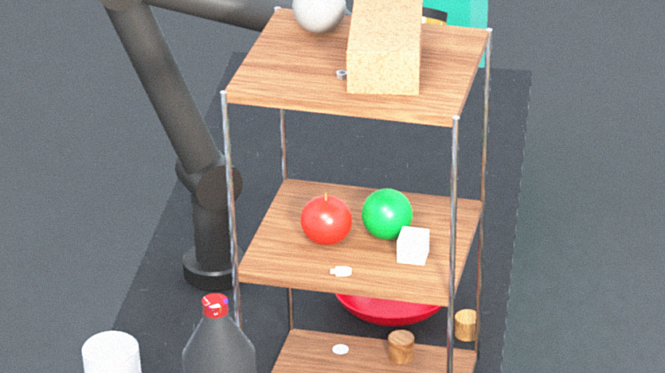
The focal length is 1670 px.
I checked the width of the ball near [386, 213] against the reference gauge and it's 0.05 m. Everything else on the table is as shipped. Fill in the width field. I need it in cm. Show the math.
Physical size = 5.0 cm (given)
So the width is 5.0 cm.
